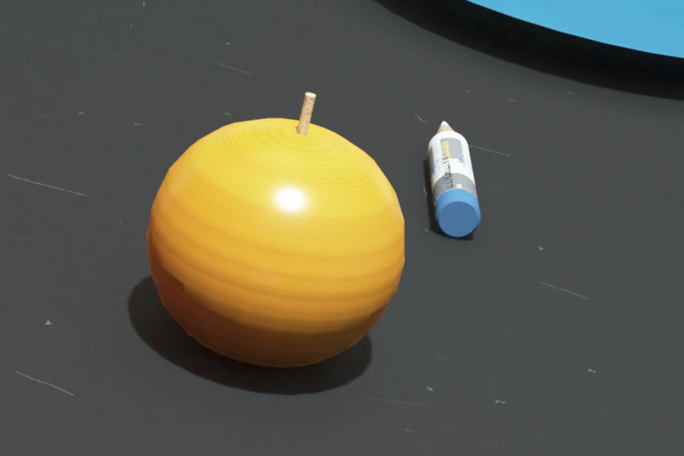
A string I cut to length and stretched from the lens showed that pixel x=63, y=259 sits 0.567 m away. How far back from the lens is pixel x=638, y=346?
0.609 m
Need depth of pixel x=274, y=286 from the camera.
0.486 m
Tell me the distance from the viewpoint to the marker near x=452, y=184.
0.669 m
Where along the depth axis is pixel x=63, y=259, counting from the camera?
0.567 m
